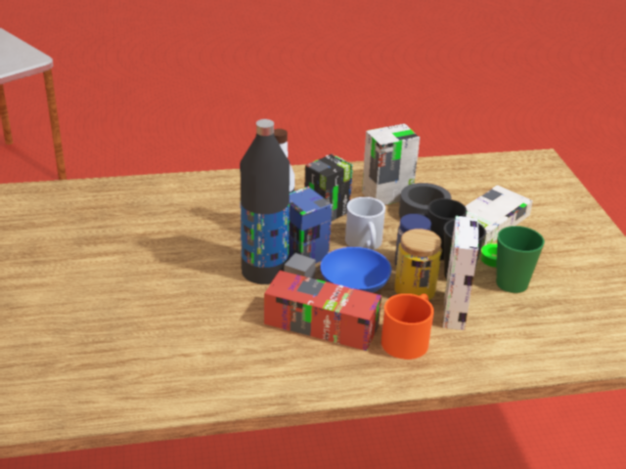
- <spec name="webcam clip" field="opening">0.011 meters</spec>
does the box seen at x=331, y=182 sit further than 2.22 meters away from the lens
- nope
